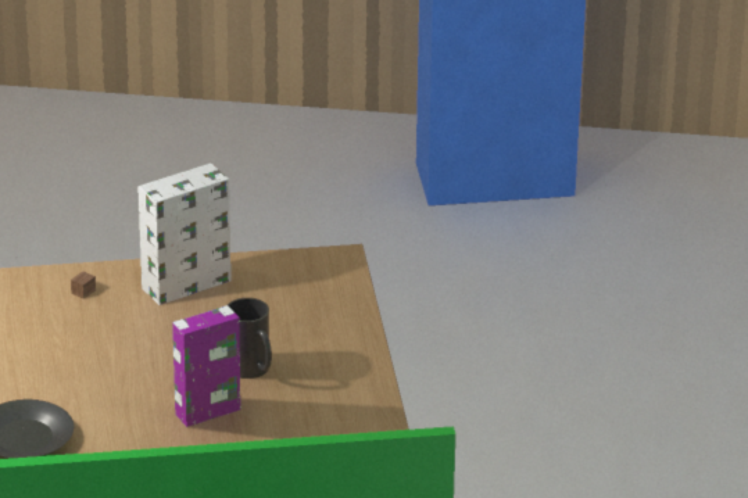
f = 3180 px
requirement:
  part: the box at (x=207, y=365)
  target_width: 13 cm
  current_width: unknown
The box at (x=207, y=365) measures 11 cm across.
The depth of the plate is 517 cm.
